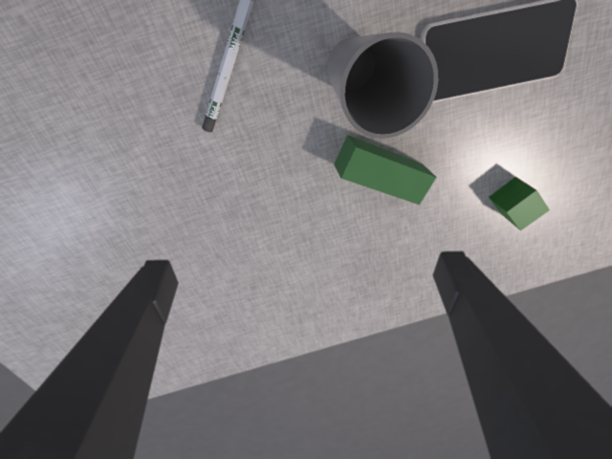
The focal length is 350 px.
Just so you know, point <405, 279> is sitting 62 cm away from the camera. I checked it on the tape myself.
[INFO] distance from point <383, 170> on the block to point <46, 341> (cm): 61
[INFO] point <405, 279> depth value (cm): 62
